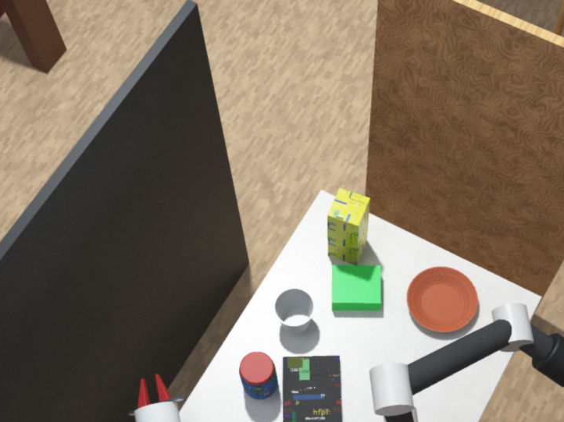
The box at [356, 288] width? My estimate is 10 centimetres.
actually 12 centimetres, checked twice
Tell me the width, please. 12 centimetres
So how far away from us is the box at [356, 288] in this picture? The depth is 228 centimetres.
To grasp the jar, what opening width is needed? 8 centimetres wide.
